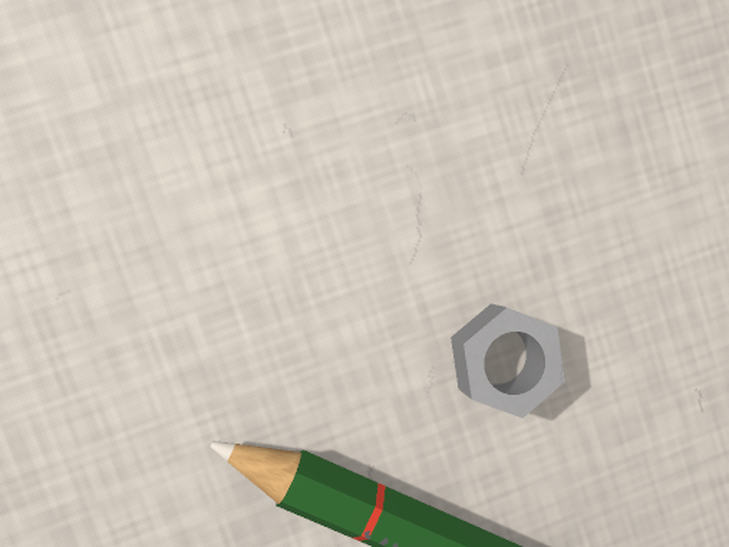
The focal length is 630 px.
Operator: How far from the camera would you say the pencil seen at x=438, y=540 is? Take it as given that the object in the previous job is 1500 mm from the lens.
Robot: 101 mm
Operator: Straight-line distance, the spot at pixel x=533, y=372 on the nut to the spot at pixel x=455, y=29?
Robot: 60 mm
